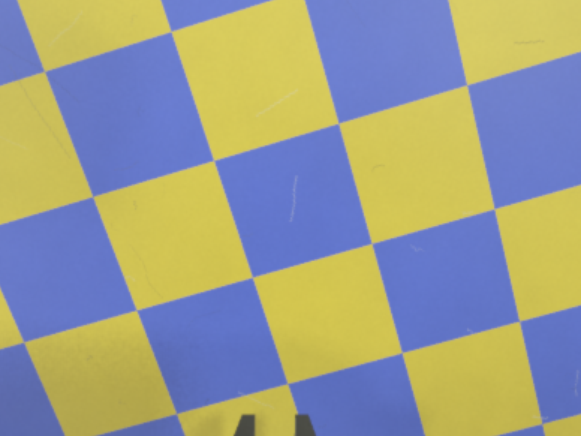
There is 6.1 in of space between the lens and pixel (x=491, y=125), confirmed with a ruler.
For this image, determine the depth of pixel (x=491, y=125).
6.1 in
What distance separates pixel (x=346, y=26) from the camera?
5.8 in
